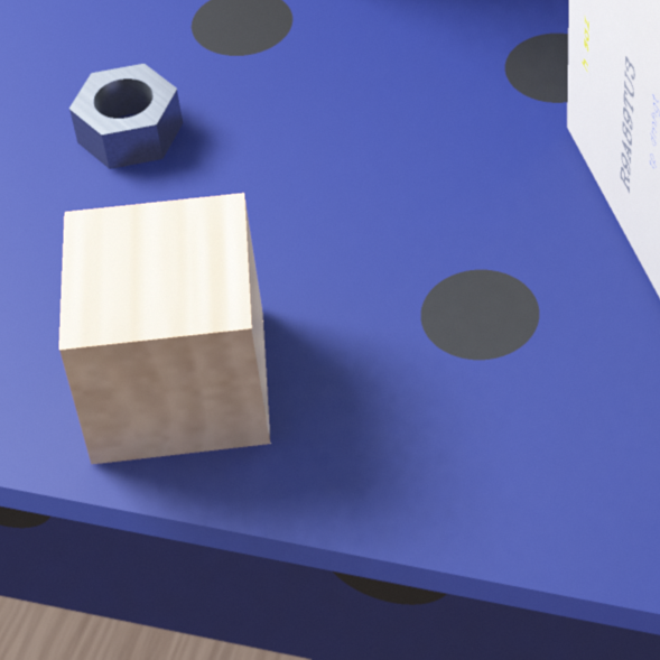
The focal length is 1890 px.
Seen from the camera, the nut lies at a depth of 33.2 cm.
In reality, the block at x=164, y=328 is 2.9 cm wide.
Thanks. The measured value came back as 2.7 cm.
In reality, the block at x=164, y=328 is 2.7 cm wide.
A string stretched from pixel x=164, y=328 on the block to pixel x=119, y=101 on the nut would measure 7.3 cm.
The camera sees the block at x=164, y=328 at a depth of 24.8 cm.
